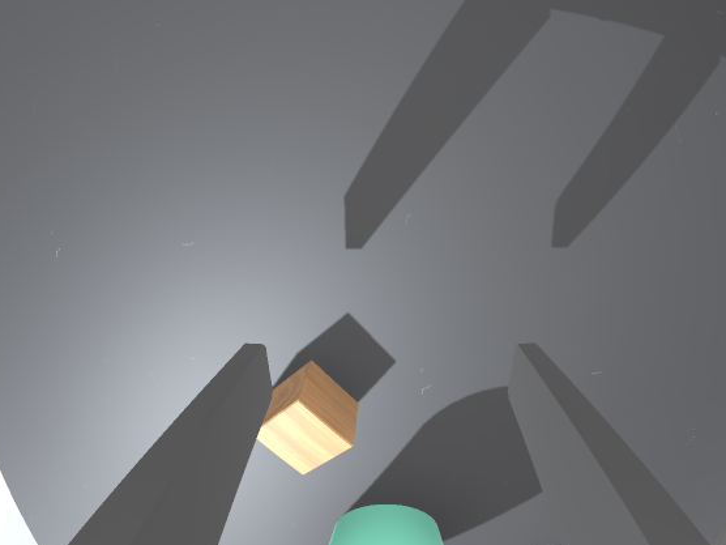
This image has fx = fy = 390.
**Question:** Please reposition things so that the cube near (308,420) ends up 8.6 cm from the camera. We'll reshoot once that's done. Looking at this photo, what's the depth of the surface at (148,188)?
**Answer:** 12.9 cm

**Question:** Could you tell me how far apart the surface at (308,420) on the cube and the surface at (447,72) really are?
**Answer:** 12.2 cm

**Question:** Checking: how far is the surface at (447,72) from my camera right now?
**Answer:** 11.1 cm

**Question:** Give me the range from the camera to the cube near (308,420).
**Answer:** 12.3 cm

